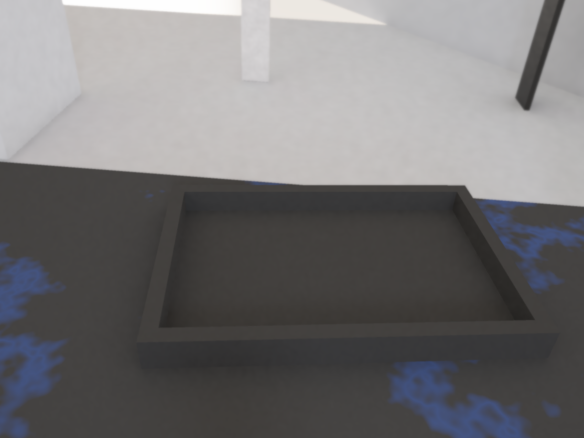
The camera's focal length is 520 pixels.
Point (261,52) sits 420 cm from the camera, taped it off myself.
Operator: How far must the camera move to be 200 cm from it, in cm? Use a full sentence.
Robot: That comes to 220 cm.
